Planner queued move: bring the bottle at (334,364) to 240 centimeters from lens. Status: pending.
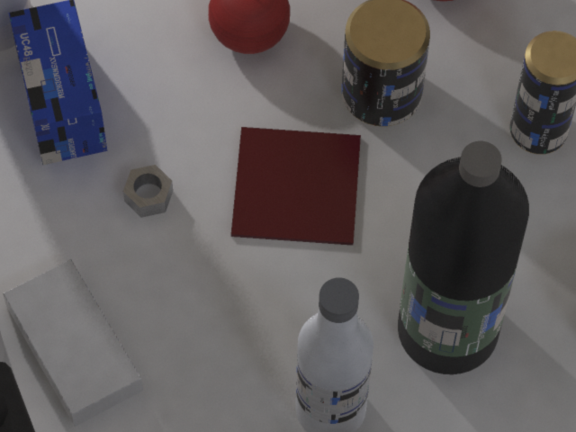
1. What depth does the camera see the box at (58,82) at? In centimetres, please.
182 centimeters
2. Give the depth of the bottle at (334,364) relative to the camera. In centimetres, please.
162 centimeters
